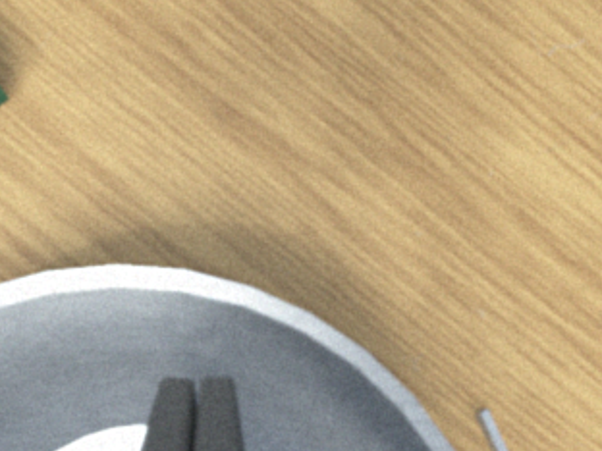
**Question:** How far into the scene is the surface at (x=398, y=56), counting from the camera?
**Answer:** About 151 mm.

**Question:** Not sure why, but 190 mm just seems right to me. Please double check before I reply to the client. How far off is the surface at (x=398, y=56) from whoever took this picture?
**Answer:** About 151 mm.

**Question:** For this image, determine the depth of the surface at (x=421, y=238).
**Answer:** About 142 mm.

